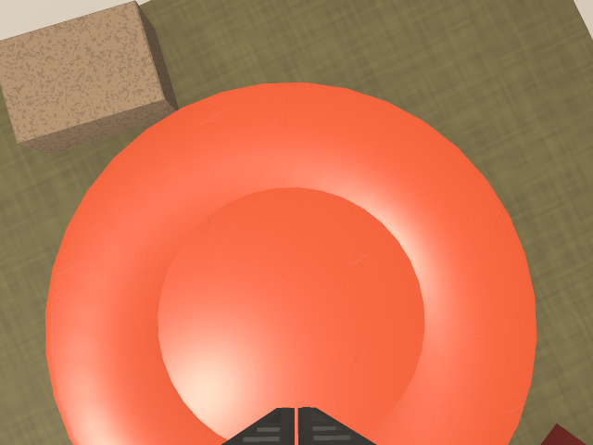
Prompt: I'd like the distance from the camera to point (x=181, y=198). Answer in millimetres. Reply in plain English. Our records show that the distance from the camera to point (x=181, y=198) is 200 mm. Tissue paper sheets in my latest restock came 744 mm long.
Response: 200 mm from the camera.

